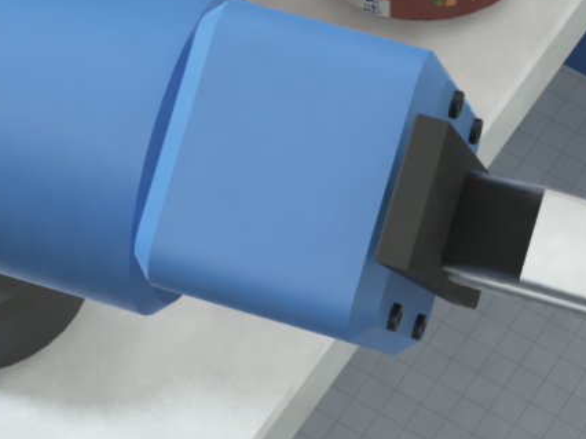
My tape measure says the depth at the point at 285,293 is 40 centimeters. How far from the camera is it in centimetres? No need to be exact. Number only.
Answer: 40
